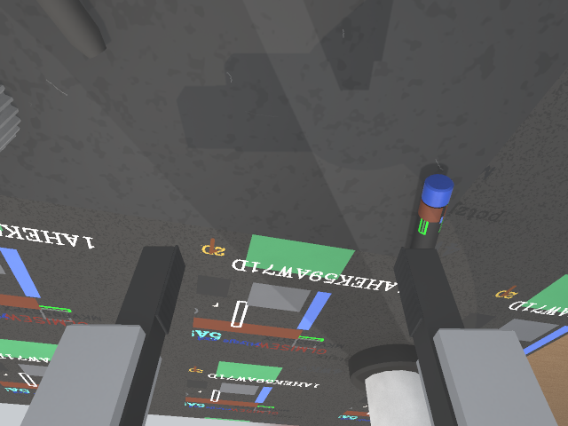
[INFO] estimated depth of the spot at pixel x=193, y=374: 41.8 centimeters
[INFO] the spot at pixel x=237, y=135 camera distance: 17.7 centimeters
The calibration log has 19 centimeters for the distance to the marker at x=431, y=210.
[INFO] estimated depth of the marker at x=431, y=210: 19 centimeters
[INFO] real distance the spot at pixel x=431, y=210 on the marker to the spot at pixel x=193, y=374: 34.3 centimeters
